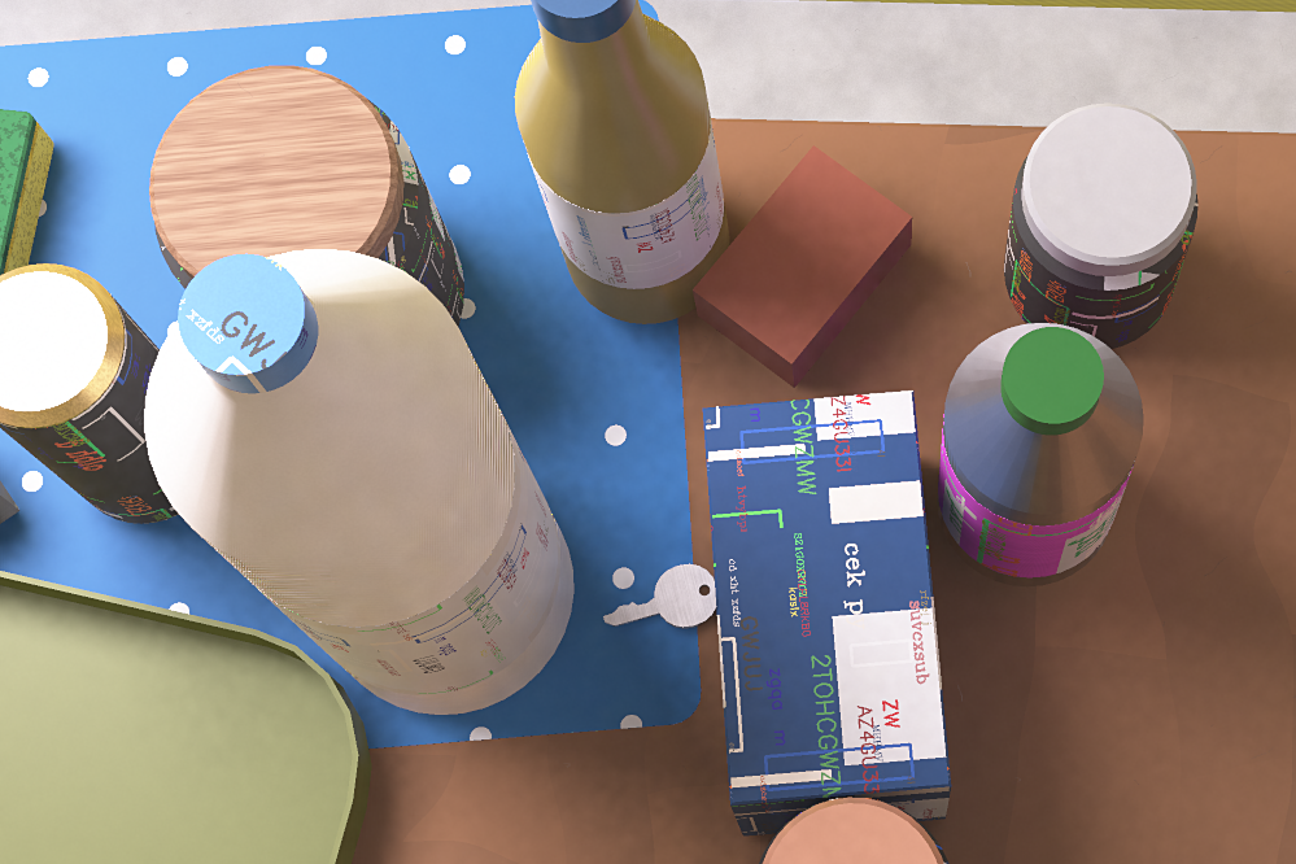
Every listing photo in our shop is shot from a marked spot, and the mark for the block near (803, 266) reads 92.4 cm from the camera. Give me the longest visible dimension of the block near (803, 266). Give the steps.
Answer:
Depth ≈ 92.4 cm (your figure)
Edge pixels: (738, 345), (868, 185)
Apparent size = √((868 − 738)² + (345 − 185)²) = 206 px
Focal length ≈ 2620 px
Physical size = depth × apparent size ÷ focal length = 92.4 × 206 ÷ 2620 = 7.3 cm
